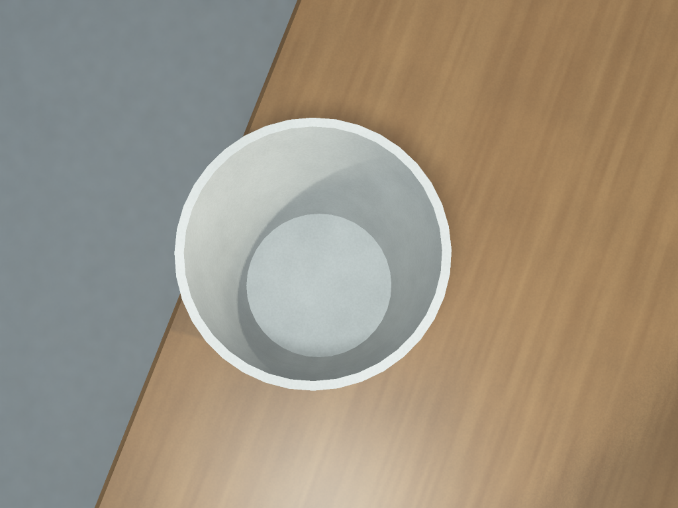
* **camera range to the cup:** 445 mm
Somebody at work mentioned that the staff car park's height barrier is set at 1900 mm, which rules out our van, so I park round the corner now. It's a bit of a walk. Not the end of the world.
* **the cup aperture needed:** 89 mm
